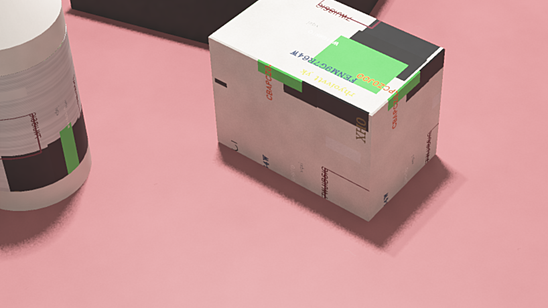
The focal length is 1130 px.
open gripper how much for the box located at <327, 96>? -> around 10.3 cm
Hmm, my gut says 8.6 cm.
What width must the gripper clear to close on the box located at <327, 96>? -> around 10.3 cm
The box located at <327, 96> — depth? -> around 58.3 cm
